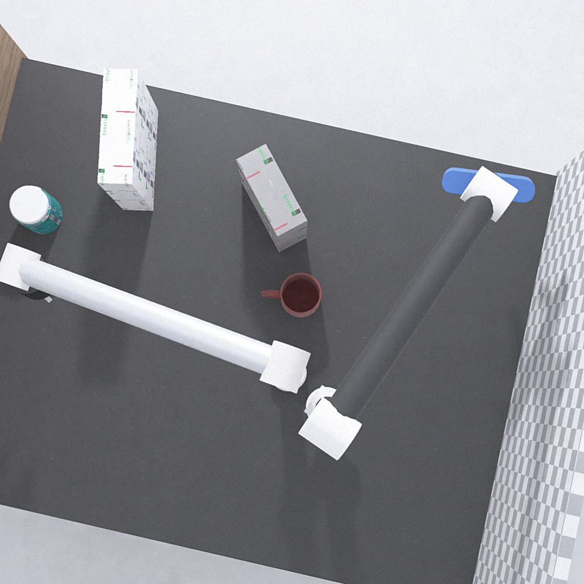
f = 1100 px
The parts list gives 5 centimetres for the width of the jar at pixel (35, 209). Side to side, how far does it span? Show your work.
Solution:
True span ≈ 5.0 cm, as given
No estimate is needed, so the answer is 5.0 cm.
